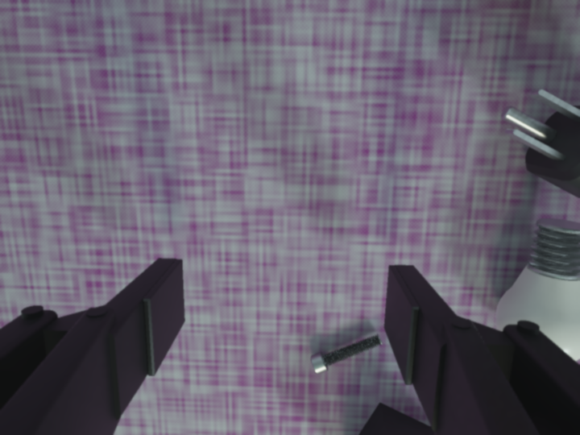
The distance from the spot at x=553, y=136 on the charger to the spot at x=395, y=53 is 0.058 metres.
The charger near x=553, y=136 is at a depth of 0.139 metres.
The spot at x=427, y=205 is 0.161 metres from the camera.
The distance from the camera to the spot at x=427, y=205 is 0.161 metres.
